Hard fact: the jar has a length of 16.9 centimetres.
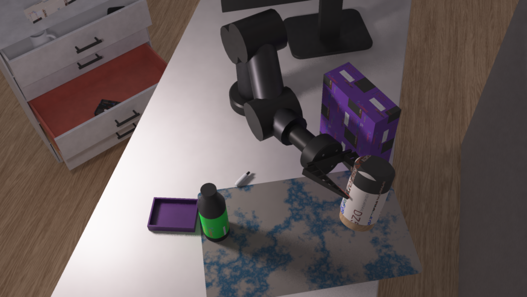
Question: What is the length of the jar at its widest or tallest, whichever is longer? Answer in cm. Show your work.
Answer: Real size = 16.9 cm (as stated)
So the length is 16.9 cm.
